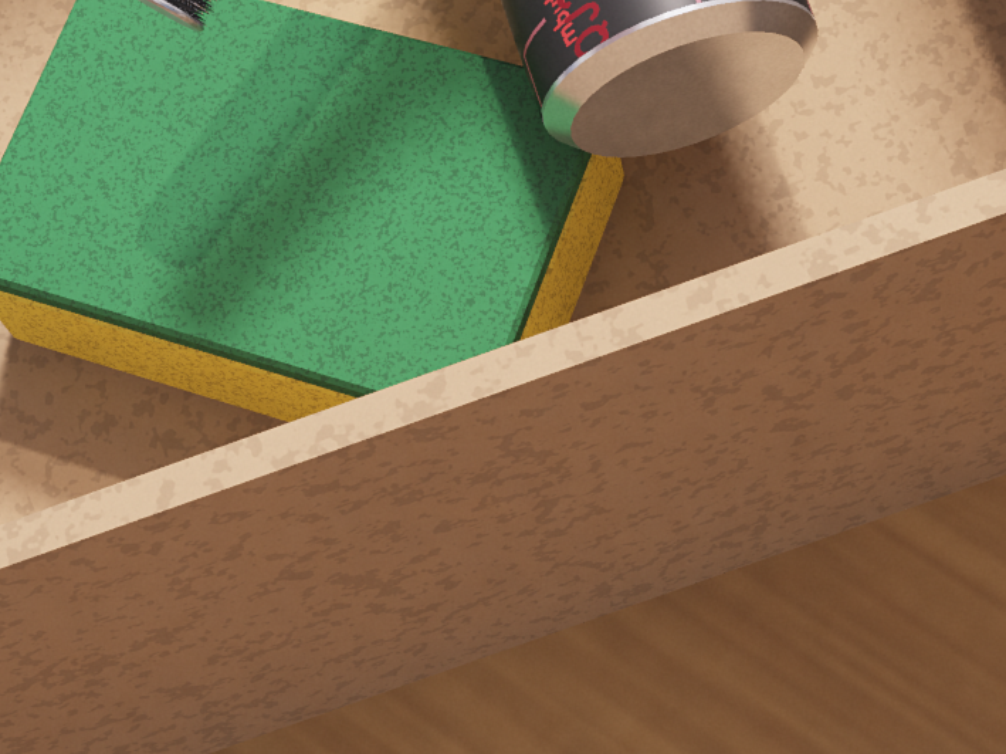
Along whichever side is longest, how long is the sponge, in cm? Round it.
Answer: 12 centimeters
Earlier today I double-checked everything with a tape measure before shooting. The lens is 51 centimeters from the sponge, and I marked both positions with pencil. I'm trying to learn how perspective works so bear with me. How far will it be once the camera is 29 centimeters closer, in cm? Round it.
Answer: 22 centimeters
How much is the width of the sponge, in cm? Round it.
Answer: 8 centimeters
